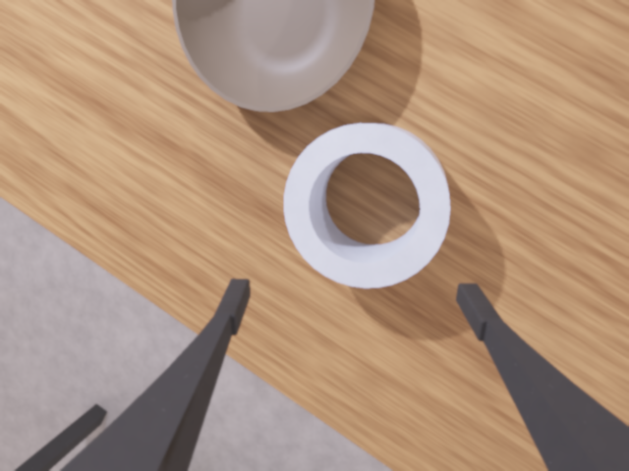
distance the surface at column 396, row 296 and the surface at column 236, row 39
~9.4 inches
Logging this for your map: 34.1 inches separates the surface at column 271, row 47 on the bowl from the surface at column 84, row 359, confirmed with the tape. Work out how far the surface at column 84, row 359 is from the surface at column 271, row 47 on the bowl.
34.1 inches
